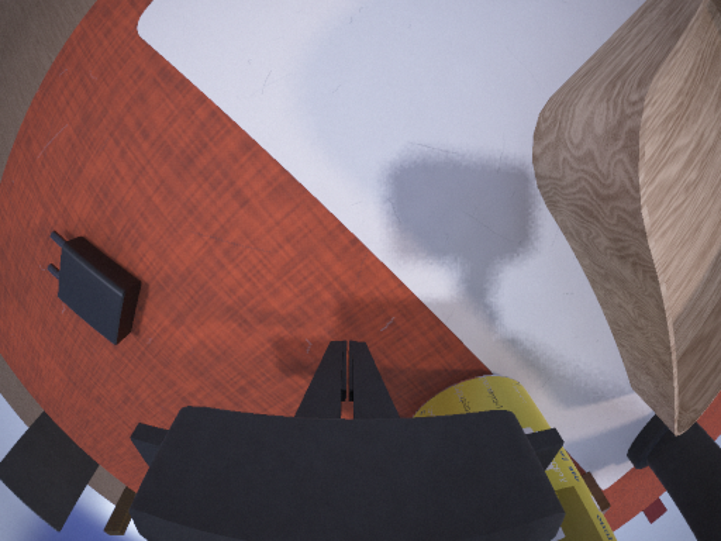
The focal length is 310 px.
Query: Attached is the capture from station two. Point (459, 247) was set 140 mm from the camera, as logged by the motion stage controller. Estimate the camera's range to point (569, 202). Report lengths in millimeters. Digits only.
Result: 110
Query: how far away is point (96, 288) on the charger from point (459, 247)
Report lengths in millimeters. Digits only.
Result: 191
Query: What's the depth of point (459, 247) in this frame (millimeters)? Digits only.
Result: 140
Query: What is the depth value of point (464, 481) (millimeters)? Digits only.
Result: 39
